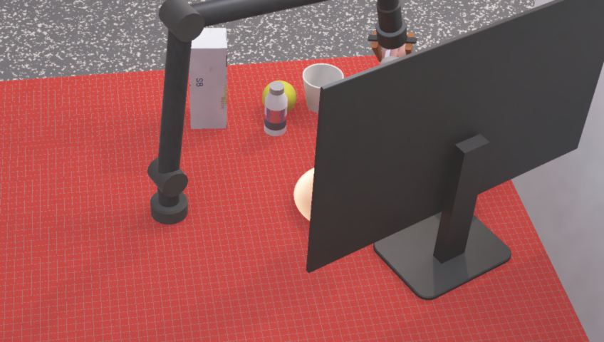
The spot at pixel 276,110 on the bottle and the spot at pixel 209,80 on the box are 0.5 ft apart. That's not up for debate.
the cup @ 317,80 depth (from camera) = 7.4 ft
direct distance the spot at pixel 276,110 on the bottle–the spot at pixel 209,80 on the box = 0.5 ft
